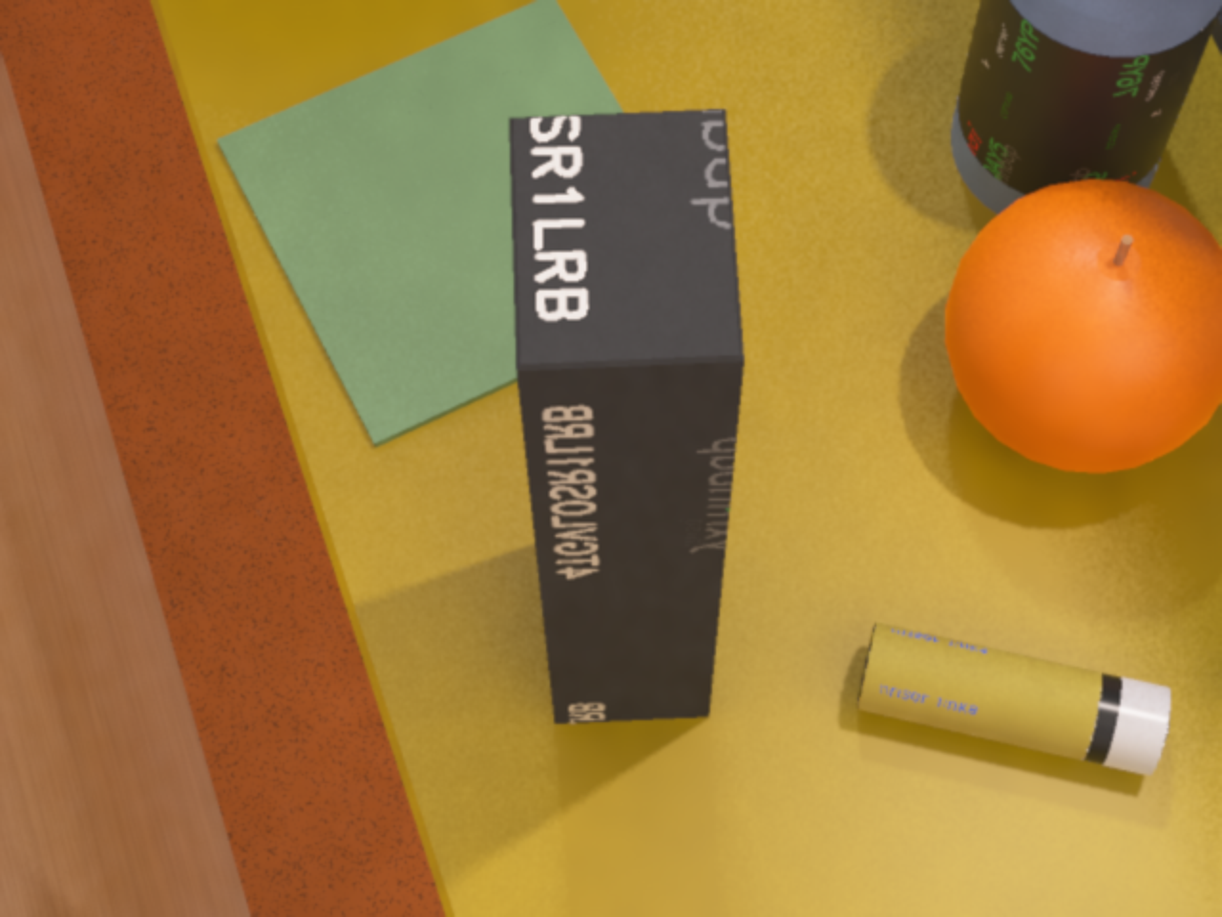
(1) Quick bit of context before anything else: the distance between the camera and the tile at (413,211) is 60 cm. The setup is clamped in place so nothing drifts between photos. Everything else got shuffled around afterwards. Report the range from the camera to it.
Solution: 60 cm
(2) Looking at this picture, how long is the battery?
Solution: 7 cm
